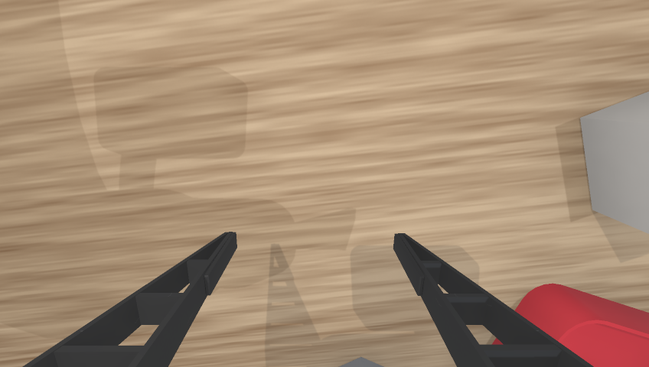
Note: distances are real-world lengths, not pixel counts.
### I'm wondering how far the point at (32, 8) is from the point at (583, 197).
12.8 inches

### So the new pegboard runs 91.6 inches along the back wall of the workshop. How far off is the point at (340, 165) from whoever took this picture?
6.6 inches

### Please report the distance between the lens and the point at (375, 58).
5.9 inches

